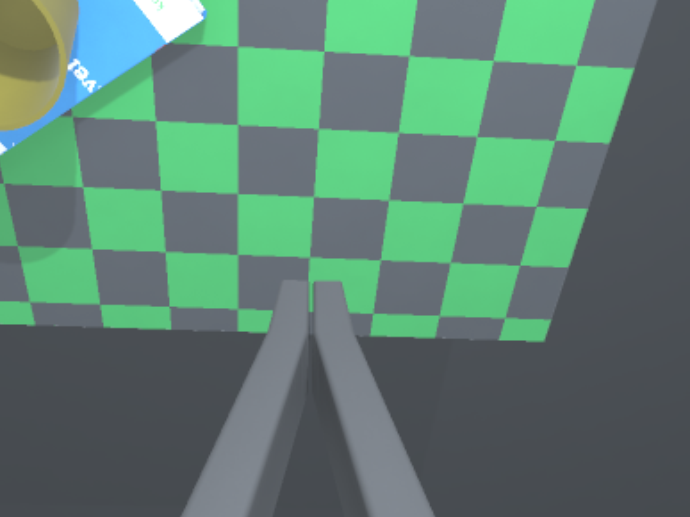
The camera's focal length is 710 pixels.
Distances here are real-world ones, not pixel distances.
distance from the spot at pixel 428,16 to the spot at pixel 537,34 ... 7 centimetres
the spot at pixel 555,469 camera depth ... 176 centimetres
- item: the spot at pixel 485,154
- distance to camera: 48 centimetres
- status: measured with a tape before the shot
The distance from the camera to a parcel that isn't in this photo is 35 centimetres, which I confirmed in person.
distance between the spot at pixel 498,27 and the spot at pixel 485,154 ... 9 centimetres
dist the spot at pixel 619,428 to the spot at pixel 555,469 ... 19 centimetres
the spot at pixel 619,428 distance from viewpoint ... 166 centimetres
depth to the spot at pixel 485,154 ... 48 centimetres
